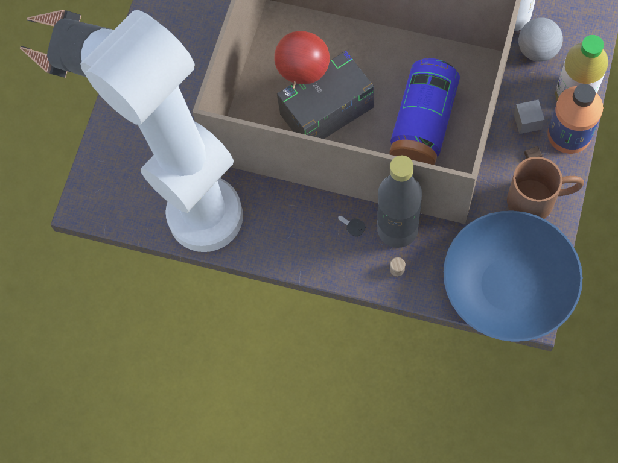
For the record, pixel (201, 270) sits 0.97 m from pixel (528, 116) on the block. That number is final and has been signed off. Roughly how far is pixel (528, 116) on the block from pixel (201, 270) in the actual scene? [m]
0.97 m
